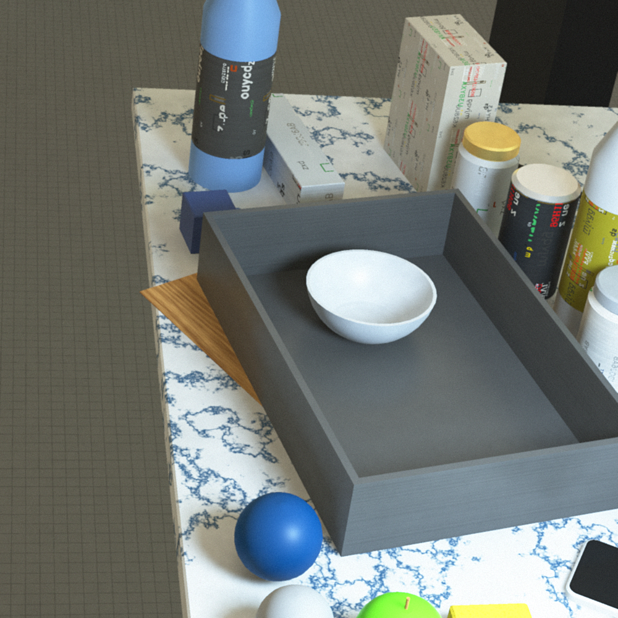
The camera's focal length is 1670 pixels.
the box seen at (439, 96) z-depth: 1.67 meters.
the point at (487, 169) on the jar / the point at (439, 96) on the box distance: 0.1 meters.
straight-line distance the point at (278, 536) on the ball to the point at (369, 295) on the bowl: 0.4 meters.
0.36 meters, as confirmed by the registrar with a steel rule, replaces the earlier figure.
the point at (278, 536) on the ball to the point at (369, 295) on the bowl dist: 0.36 meters.
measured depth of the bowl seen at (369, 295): 1.42 meters.
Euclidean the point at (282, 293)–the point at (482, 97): 0.28 meters.
